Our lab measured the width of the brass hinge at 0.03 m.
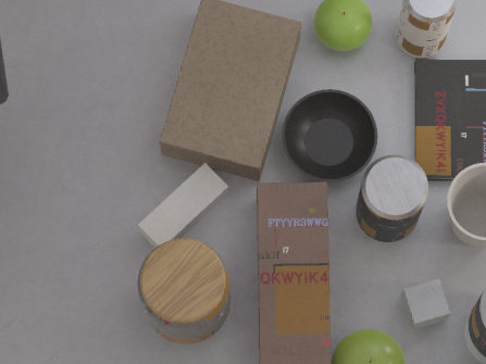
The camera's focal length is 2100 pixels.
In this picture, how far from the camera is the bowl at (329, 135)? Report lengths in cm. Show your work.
Real span: about 9.7 cm
Endpoints: (296, 102), (362, 168)
Span in pixels = sqrt((362 - 296)^2 + (168 - 102)^2) = 93 px
Depth = focal length * real span / span in pixels = 2100 * 9.7 / 93 = 219.0 cm
